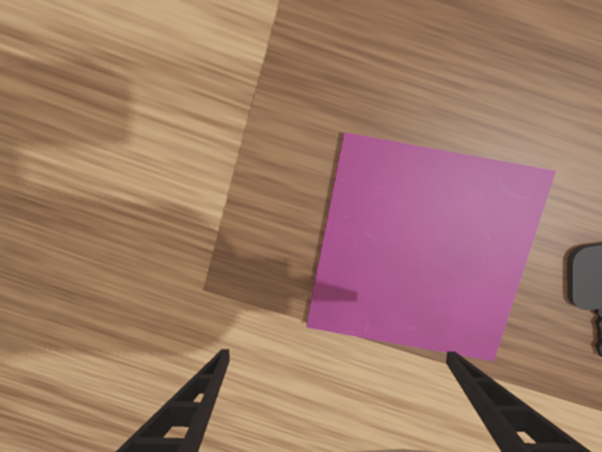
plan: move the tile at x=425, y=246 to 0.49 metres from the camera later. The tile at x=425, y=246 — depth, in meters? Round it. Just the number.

0.14

